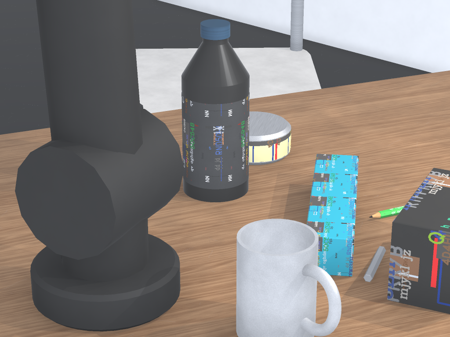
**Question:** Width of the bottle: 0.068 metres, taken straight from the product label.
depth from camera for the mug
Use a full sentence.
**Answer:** Relative to the camera, the mug sits at a depth of 0.891 metres.

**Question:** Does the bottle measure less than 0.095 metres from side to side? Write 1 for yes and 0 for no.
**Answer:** 1

